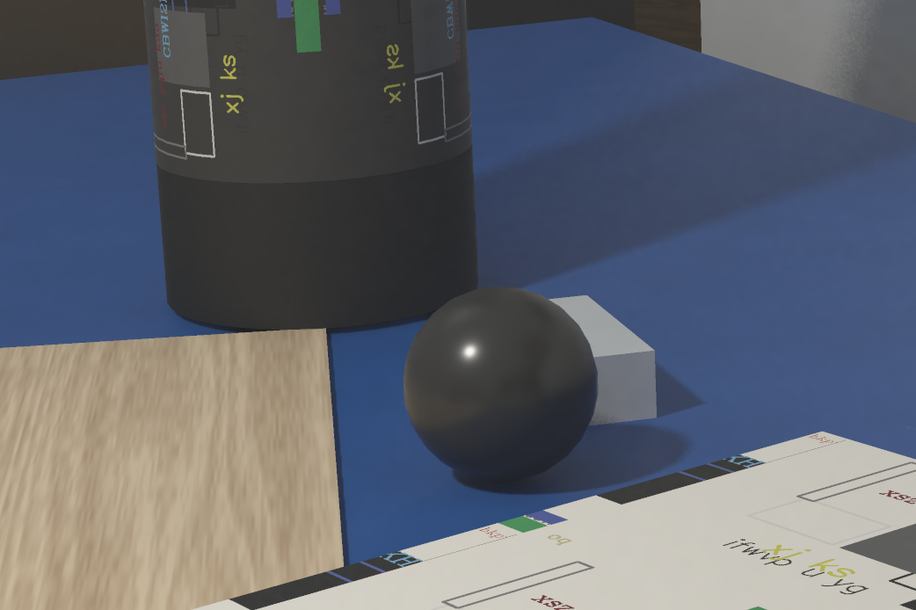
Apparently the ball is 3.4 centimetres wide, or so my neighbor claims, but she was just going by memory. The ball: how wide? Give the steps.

Depth ≈ 60.4 cm
Endpoints: (408, 412), (593, 355)
Size in pixels = sqrt((593 - 408)^2 + (412 - 355)^2) = 194 px
Focal length ≈ 2790 px
Actual size = depth * size in pixels / focal length = 60.4 * 194 / 2790 = 4.2 cm
